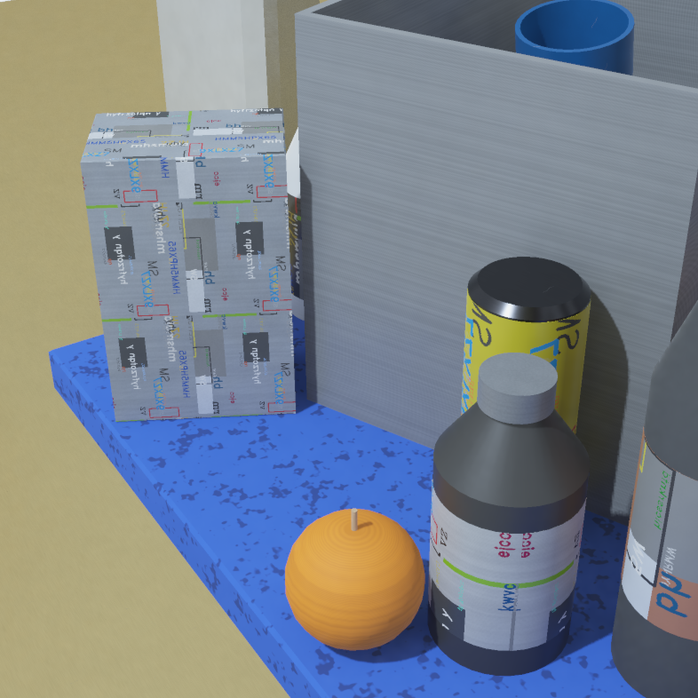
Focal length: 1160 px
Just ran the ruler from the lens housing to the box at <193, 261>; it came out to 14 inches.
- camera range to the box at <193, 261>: 14 inches
